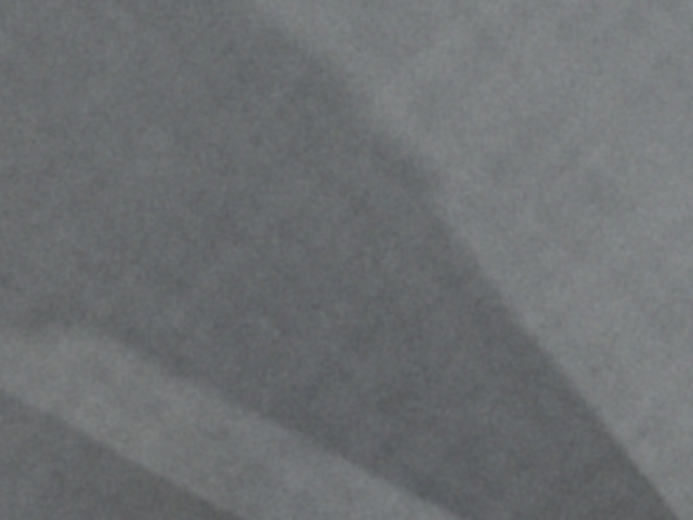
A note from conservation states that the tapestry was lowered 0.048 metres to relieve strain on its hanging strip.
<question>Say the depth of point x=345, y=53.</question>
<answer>Around 0.099 metres.</answer>
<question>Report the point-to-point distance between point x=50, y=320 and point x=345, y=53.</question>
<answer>Around 0.05 metres.</answer>
